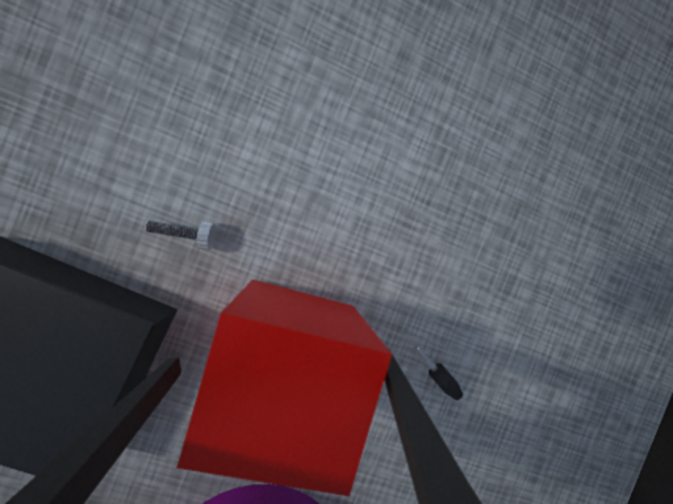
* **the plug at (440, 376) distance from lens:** 0.167 metres.
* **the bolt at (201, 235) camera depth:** 0.141 metres.
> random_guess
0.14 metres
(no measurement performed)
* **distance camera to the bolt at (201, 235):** 0.141 metres.
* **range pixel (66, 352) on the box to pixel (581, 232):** 0.275 metres.
